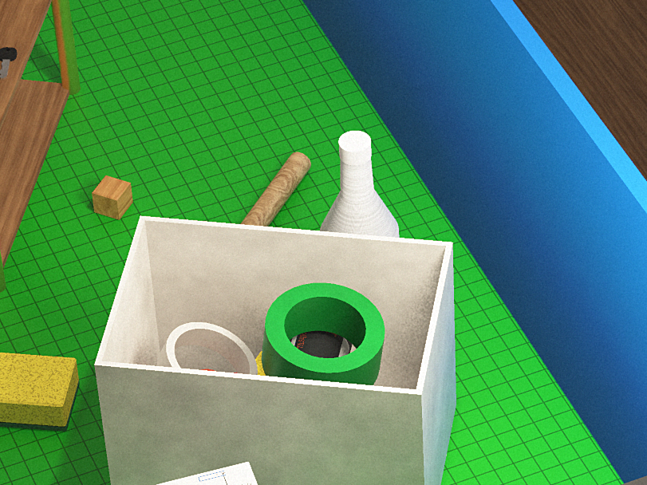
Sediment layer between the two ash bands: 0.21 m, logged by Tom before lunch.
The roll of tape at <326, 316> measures 0.11 m across.
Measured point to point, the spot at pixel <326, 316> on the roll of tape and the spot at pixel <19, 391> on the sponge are 0.34 m apart.
